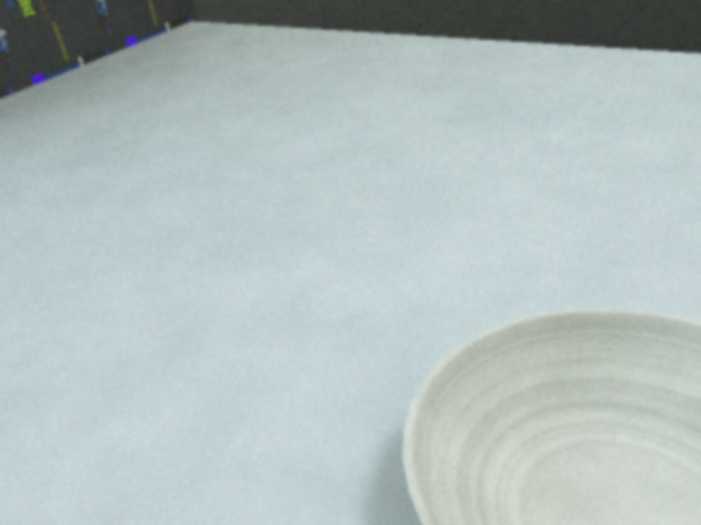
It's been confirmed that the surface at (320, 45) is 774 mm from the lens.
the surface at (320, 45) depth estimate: 774 mm
